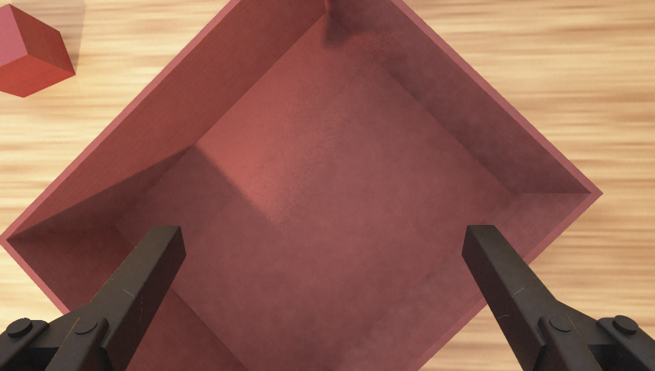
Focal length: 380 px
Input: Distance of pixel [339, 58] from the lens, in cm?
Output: Roughly 22.6 cm.
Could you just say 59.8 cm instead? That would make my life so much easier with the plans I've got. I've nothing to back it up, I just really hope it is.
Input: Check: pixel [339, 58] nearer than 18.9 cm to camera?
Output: No.
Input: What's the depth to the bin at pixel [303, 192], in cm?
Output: Roughly 22.5 cm.
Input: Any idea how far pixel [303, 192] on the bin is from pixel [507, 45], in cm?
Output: Roughly 14.8 cm.
